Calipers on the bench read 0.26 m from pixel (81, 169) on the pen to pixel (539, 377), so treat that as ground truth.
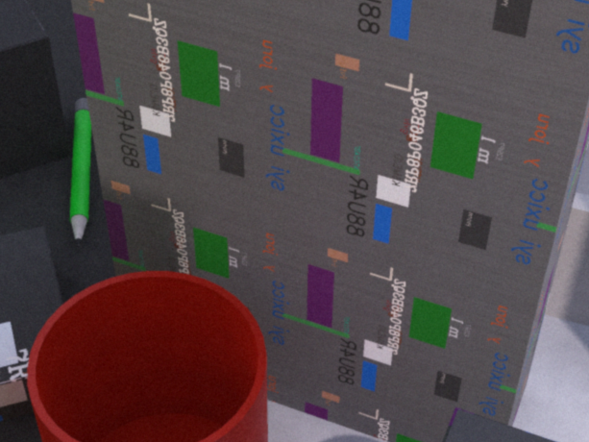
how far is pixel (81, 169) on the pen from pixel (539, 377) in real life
The answer is 0.26 m.

